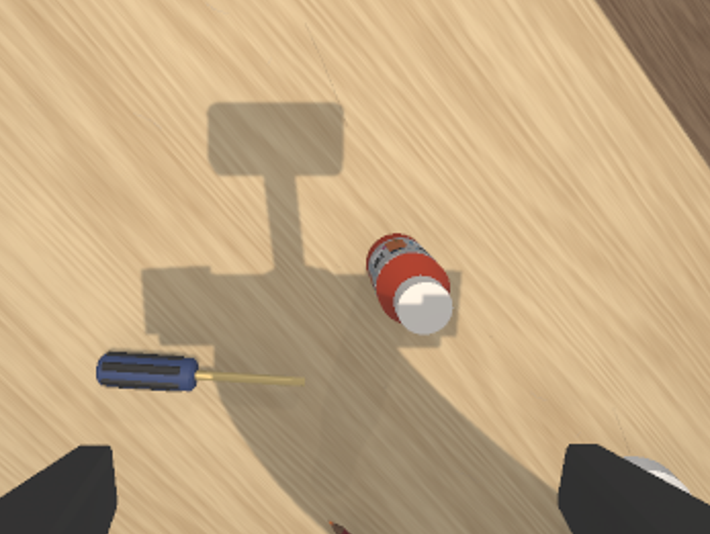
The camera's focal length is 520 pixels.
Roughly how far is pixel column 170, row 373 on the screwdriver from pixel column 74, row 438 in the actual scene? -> ~11.5 cm
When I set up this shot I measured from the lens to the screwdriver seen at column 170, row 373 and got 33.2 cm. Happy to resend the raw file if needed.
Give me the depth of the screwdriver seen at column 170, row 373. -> 33.2 cm
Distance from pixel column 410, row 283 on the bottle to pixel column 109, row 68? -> ~22.4 cm
